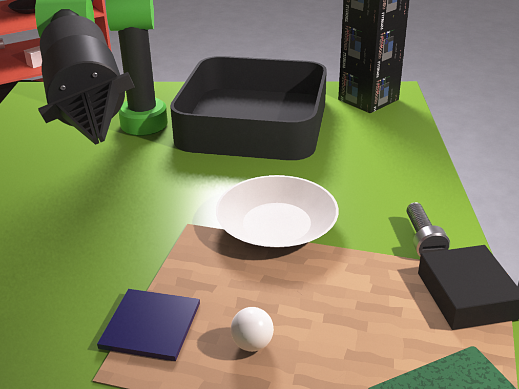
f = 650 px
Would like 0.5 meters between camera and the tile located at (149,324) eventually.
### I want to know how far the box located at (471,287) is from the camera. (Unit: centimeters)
approximately 64.7 cm

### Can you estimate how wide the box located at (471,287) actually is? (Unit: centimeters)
approximately 8.2 cm

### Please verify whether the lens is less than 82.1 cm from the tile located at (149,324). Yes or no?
yes

